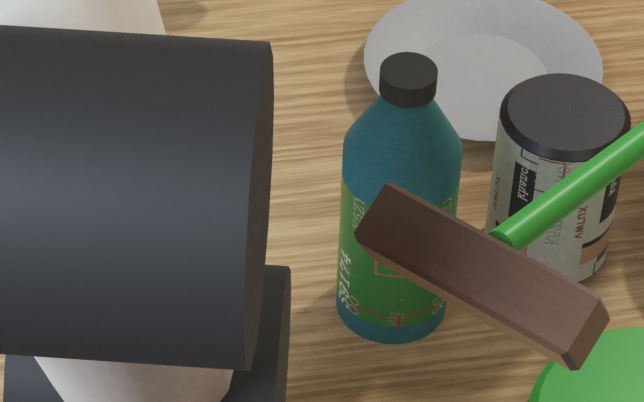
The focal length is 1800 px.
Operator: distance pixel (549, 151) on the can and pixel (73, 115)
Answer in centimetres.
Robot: Close to 51.3 centimetres.
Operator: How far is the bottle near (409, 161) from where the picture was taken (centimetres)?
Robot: It's about 94.1 centimetres away.
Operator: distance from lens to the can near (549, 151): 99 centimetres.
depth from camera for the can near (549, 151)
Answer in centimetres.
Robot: The camera is 99 centimetres from the can near (549, 151).
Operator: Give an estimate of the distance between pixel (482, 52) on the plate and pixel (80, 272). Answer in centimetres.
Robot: I get 73 centimetres.
